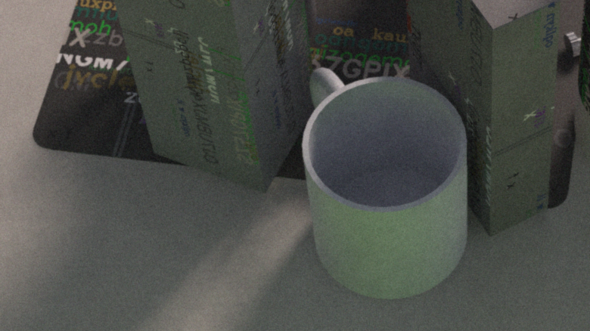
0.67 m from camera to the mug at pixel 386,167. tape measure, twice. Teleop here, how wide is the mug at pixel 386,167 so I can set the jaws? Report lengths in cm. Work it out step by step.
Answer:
Depth = 67.0 cm, as given
Opposite edges: (307, 183), (466, 183)
Span in pixels = 466 - 307 = 159 px
Focal length ≈ 1790 px
Actual span = depth × span in pixels / focal length = 67.0 × 159 / 1790 = 6.0 cm
